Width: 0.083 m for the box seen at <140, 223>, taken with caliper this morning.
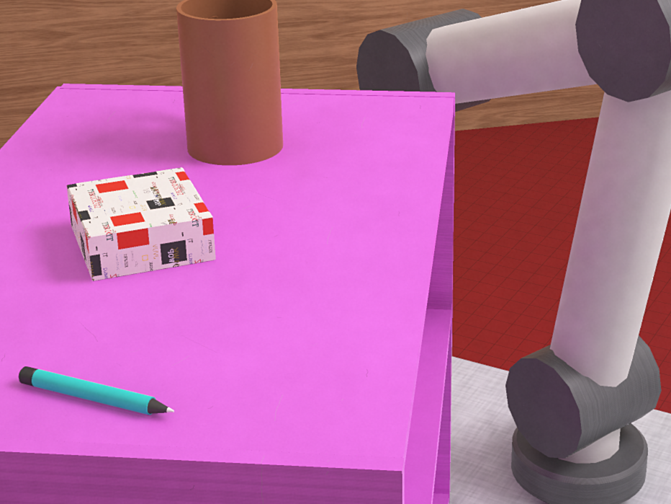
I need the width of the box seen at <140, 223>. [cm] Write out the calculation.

Actual span: about 8.3 cm (your figure)
Answer: 8.3 cm
